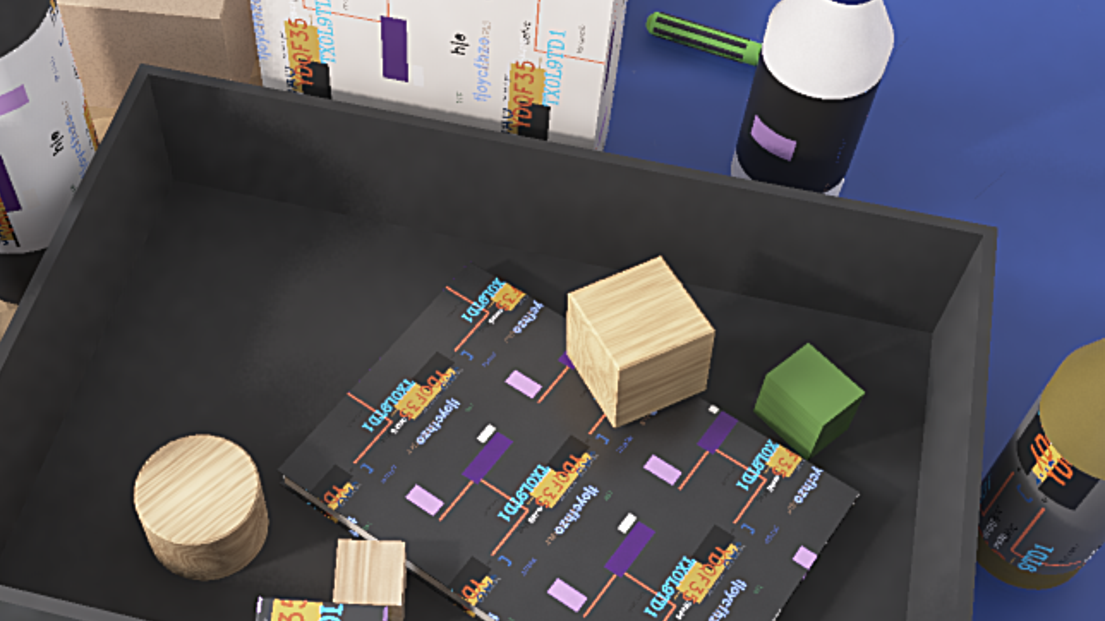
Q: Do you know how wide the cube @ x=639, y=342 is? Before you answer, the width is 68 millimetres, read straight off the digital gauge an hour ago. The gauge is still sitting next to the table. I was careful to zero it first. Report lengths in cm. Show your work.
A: Actual span ≈ 6.8 cm (from the question)
No estimate is needed, so the answer is 6.8 cm.
